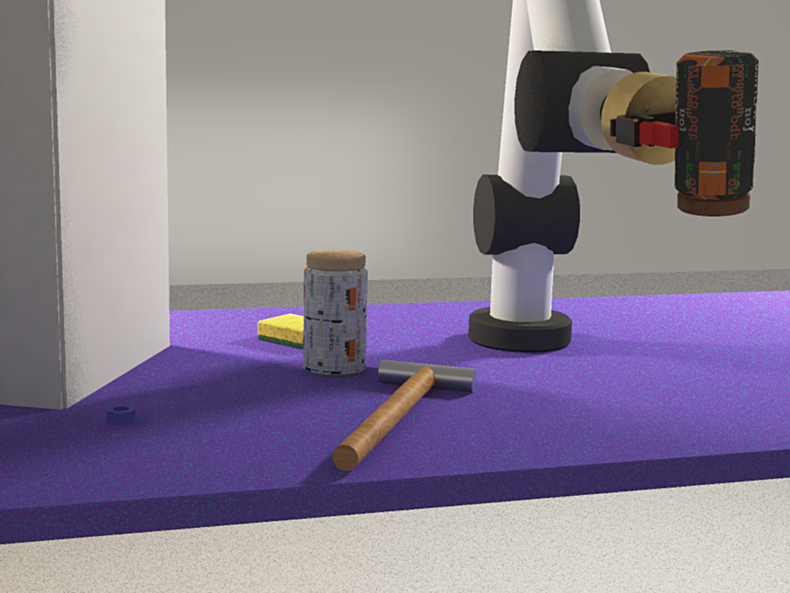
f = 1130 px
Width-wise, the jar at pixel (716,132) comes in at 6.2cm.
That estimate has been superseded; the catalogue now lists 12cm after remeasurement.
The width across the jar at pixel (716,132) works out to 12cm.
